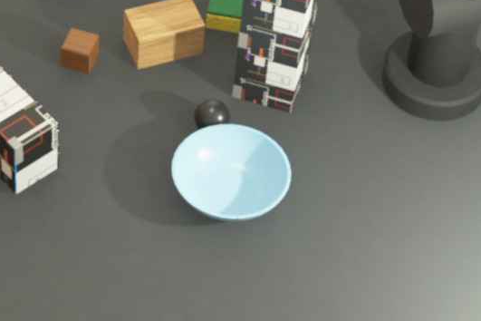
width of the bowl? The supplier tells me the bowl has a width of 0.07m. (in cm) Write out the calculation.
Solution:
Actual size = 7.0 cm (given)
There's nothing to calculate: the width is 7.0 cm.
